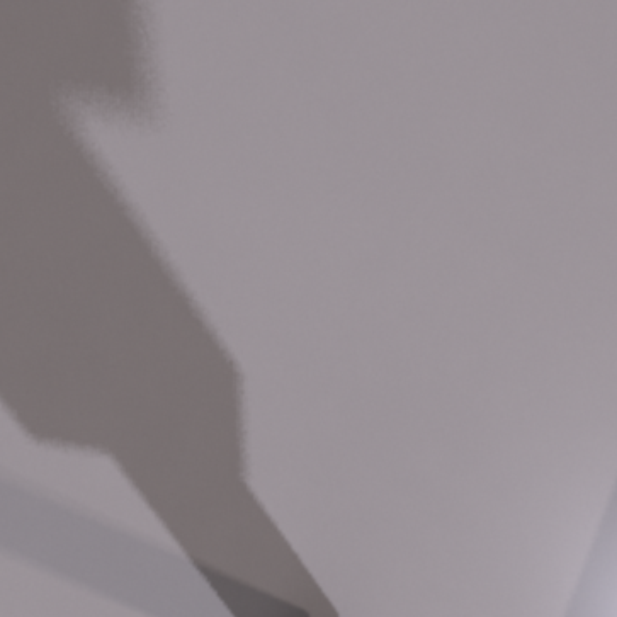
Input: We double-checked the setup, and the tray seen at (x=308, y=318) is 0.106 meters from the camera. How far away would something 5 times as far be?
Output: 0.53 meters
